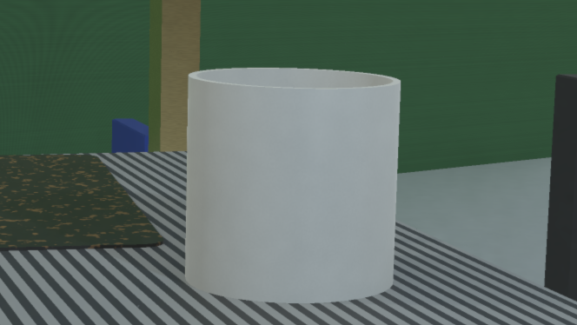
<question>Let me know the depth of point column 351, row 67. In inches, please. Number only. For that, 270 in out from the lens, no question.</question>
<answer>270</answer>
